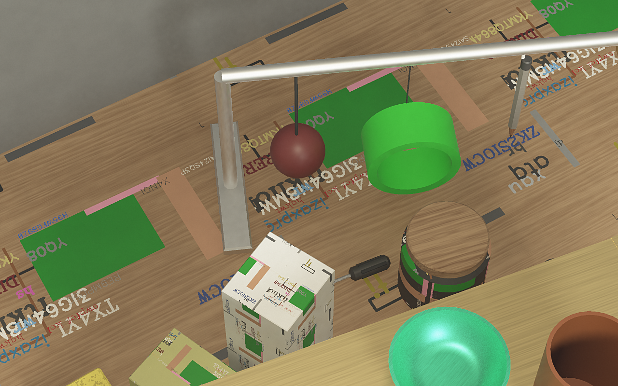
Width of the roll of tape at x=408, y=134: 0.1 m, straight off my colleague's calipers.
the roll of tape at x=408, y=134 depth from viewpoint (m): 1.5
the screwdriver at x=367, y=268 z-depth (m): 1.6
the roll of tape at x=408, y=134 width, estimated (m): 0.1
